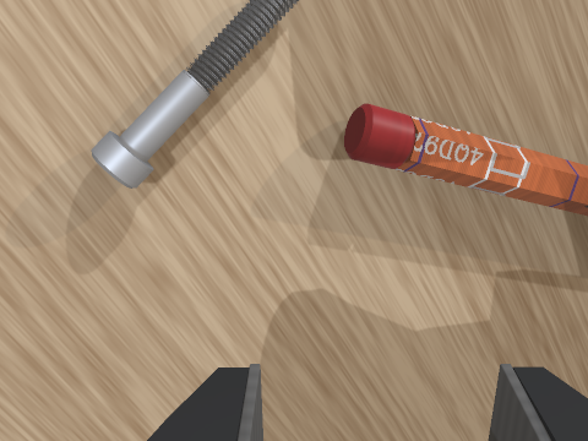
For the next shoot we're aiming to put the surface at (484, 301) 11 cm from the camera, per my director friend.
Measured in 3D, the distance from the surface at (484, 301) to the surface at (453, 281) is 1.1 cm.
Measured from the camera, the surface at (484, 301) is 12.7 cm away.
